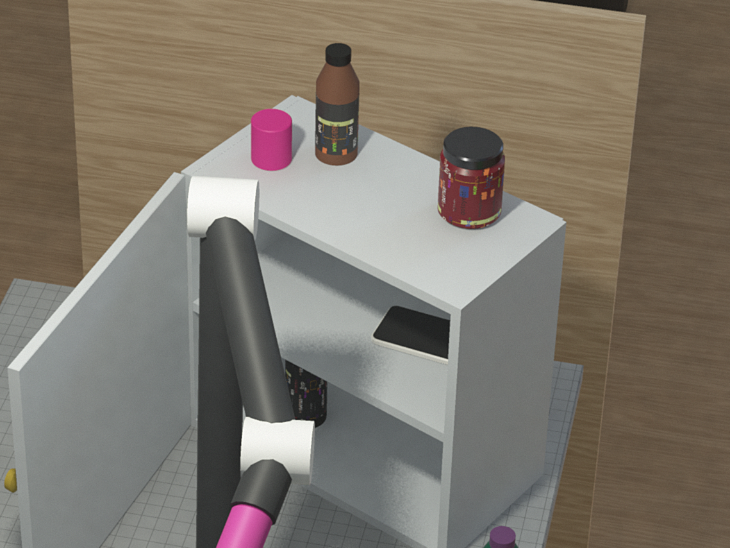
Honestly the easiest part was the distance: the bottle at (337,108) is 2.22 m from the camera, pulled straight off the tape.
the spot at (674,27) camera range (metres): 4.15
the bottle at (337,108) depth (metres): 2.22
